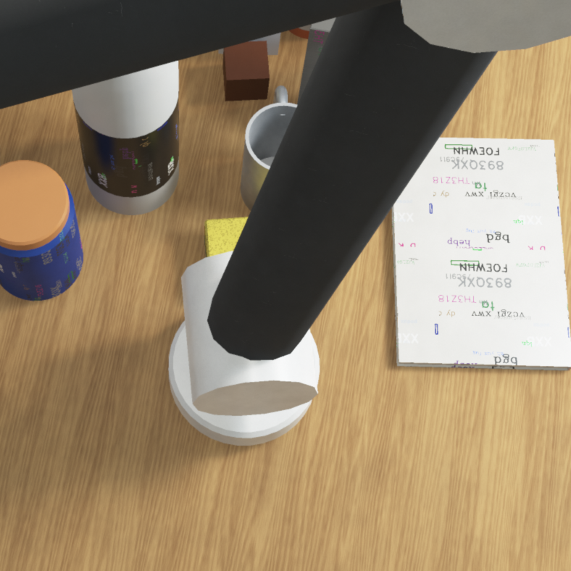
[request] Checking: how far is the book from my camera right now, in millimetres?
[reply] 1170 mm
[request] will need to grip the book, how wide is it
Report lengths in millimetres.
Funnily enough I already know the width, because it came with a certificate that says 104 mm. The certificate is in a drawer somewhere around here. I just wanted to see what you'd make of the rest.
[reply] 104 mm
